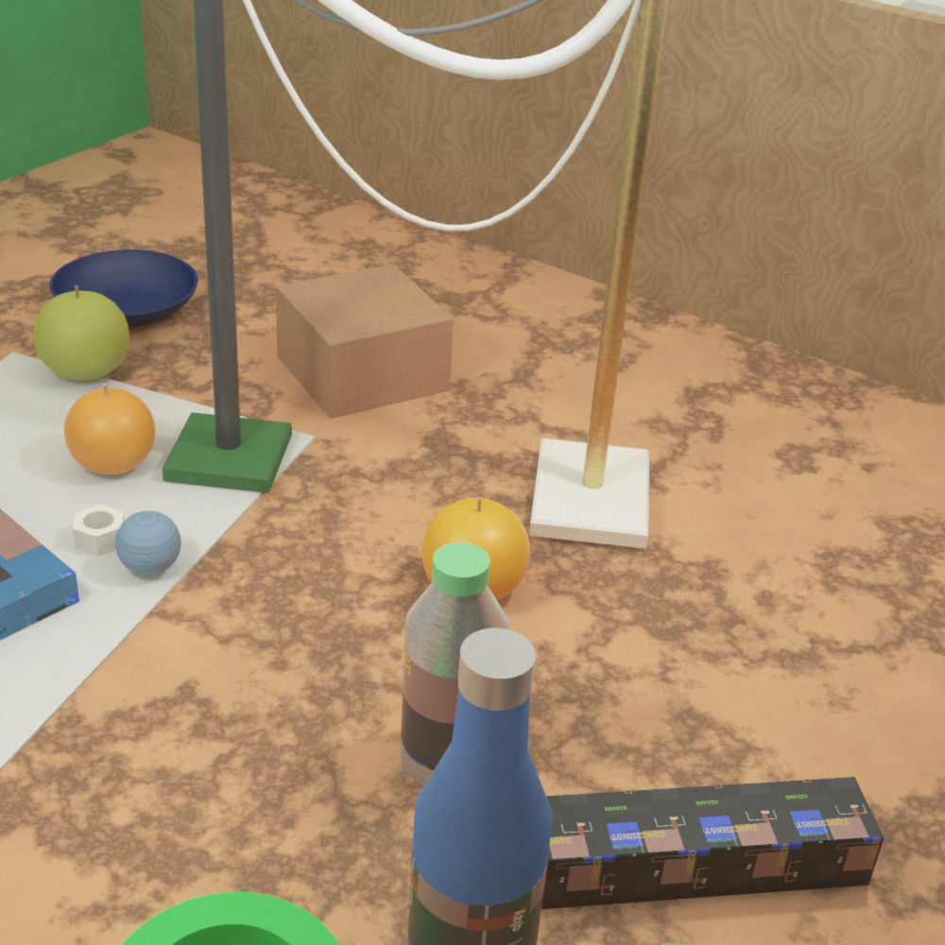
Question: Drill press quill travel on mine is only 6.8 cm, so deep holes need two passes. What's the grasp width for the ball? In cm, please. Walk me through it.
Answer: Distance ≈ 93.5 cm
Endpoints: (115, 542), (180, 542)
Size in pixels = 180 − 115 = 65 px
Focal length ≈ 1430 px
True size = distance × size in pixels ÷ focal length = 93.5 × 65 ÷ 1430 = 4.2 cm
